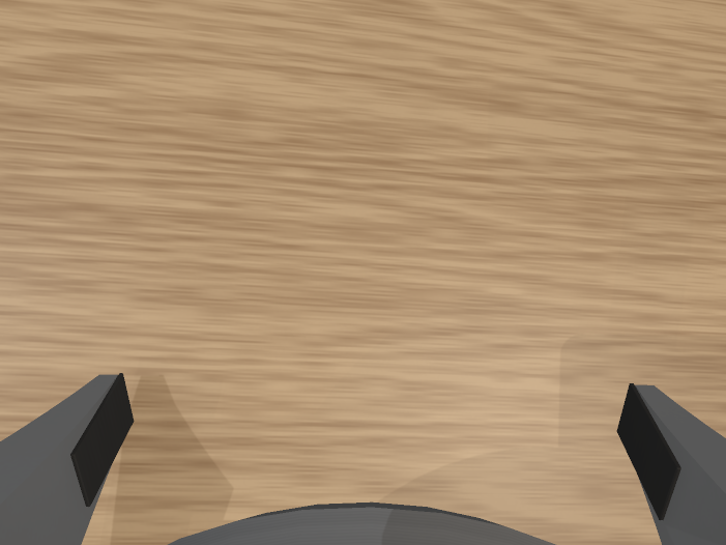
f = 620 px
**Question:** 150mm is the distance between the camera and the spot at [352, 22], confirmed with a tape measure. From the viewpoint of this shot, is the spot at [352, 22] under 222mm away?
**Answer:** yep

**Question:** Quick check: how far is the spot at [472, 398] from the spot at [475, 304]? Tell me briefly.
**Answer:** Straight line: 22mm.

